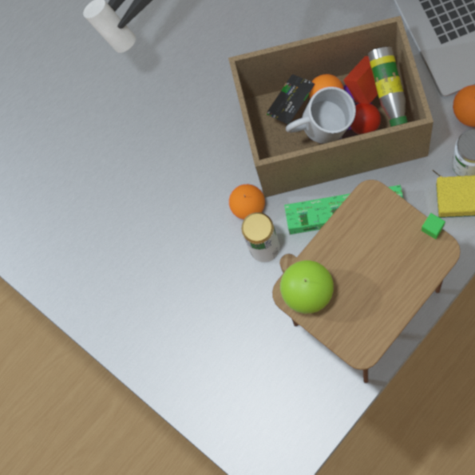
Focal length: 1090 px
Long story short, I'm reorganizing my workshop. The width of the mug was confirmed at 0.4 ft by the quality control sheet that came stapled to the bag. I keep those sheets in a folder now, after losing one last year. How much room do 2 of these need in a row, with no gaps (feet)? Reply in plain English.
Going by the figure you gave, it's 0.8 ft.
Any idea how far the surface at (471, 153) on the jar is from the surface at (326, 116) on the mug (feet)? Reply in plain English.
Between the surface at (471, 153) on the jar and the surface at (326, 116) on the mug, the distance is 1 ft.
